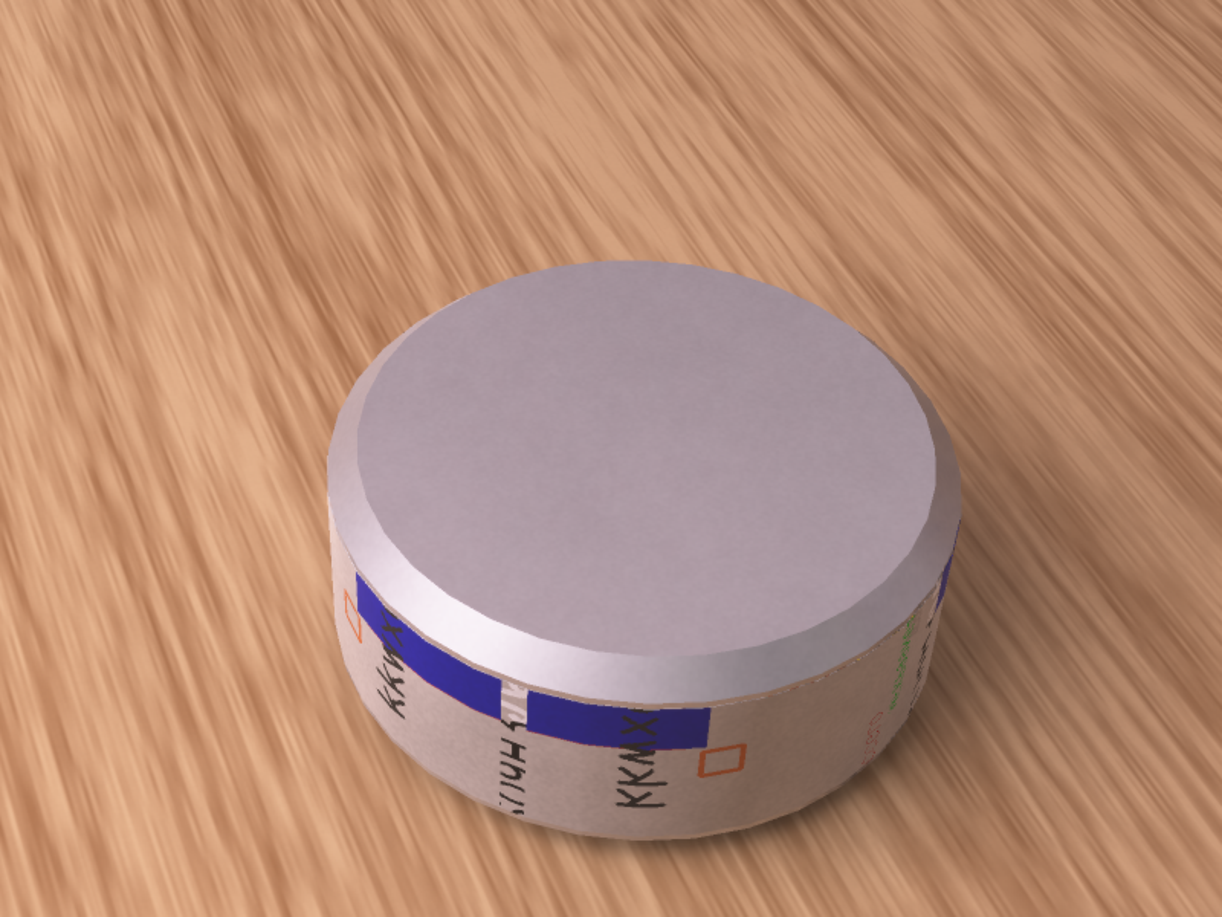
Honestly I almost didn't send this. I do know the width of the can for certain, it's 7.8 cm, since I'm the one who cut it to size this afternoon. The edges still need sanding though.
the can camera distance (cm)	27.2
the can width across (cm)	7.8
